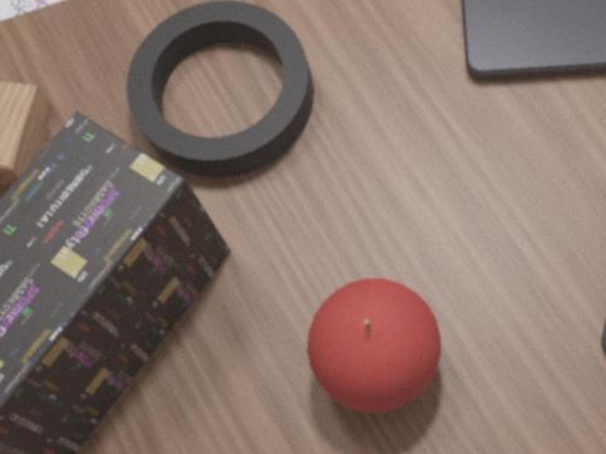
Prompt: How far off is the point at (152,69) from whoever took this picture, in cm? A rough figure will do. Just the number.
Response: 63

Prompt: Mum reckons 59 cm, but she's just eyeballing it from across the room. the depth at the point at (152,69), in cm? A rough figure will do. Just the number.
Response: 63

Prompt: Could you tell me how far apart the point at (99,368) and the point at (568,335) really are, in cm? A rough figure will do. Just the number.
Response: 24

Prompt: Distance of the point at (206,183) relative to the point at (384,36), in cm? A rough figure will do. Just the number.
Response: 14

